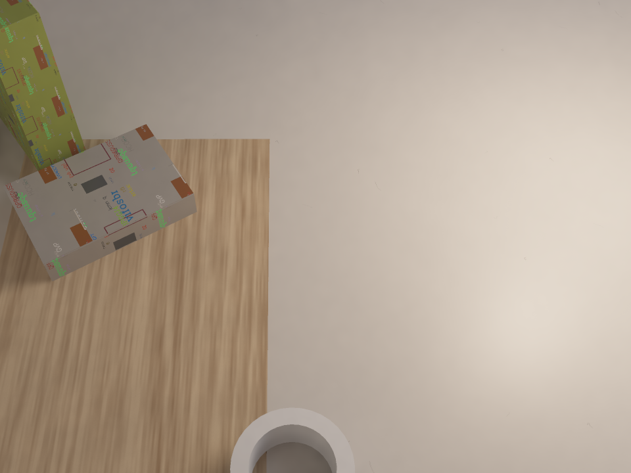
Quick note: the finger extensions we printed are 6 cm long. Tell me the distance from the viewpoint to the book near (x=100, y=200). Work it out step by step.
Actual size ~ 17.3 cm
Opposite edges: (27, 233), (173, 163)
Size in the image = sqrt((173 - 27)**2 + (233 - 163)**2) = 162 px
Focal length ~ 760 px
Distance = focal length * actual size / size in the image = 760 * 17.3 / 162 = 81.2 cm
